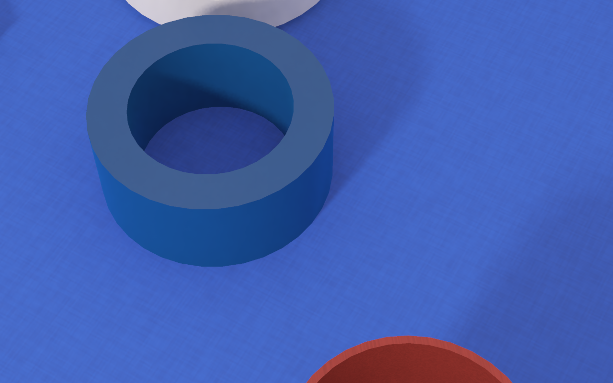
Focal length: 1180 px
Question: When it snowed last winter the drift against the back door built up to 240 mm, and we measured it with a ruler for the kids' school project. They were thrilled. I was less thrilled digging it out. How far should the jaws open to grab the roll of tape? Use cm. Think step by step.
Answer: Depth ≈ 52.8 cm
Edge pixels: (89, 140), (333, 140)
Apparent span = 333 - 89 = 244 px
Physical span = depth * apparent span / focal length = 52.8 * 244 / 1180 = 10.9 cm
